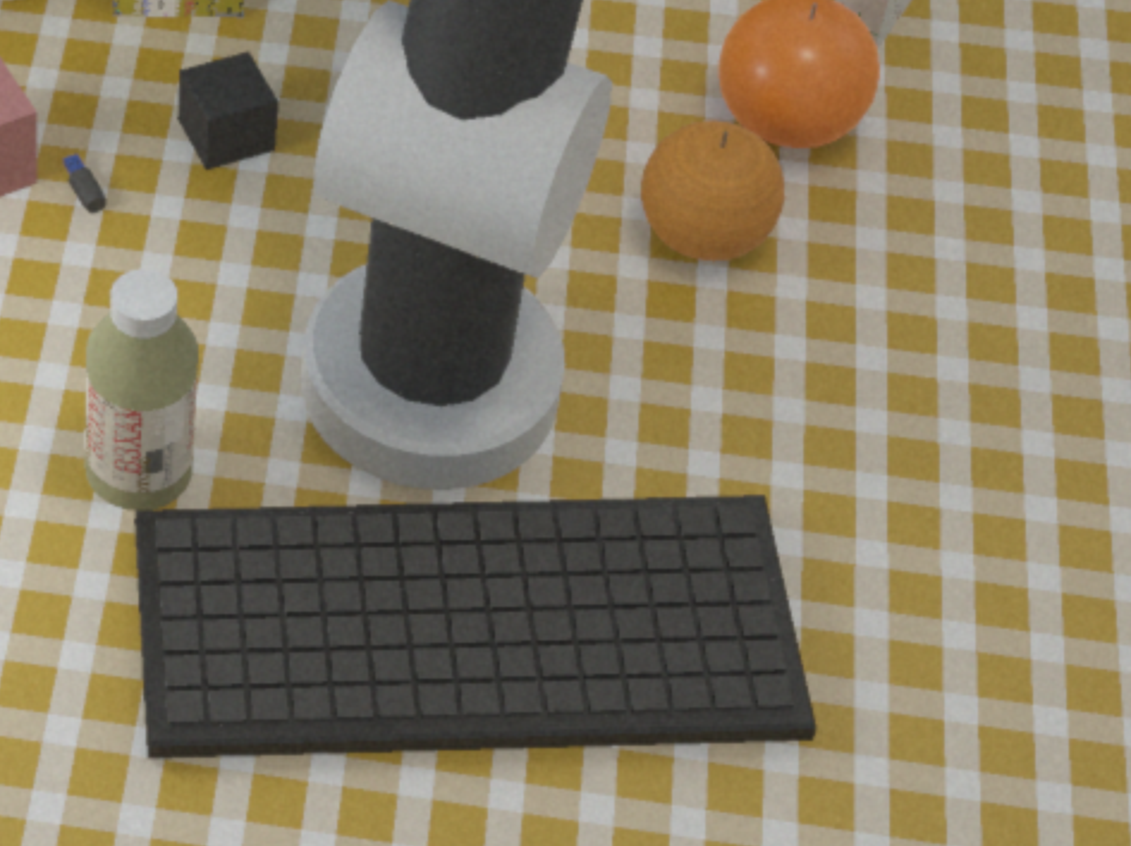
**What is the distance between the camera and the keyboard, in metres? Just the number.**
1.44

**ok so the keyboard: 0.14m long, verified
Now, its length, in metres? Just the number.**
0.14

